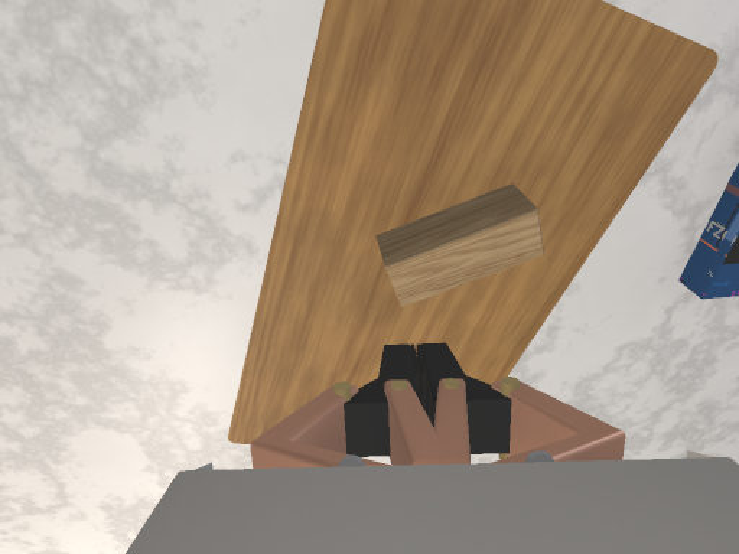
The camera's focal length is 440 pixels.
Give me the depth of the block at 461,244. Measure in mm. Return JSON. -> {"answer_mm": 275}
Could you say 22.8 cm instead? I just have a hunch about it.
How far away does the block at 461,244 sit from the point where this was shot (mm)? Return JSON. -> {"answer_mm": 275}
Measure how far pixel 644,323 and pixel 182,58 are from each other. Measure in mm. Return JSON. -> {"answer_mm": 422}
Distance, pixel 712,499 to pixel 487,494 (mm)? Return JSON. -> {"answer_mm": 32}
